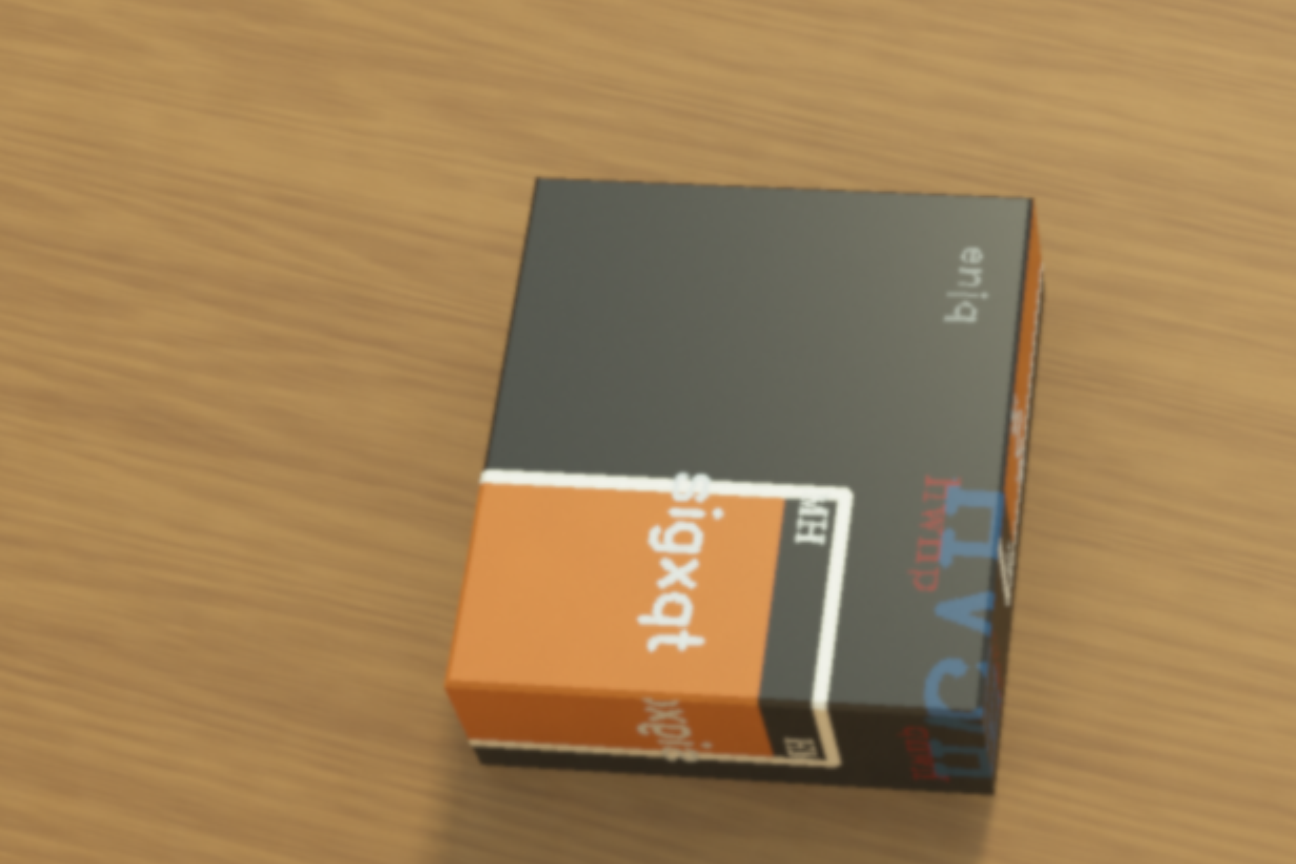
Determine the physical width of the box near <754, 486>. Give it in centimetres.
7.4
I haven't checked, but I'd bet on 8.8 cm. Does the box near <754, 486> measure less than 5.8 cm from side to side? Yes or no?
No.
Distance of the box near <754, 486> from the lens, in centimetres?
50.3
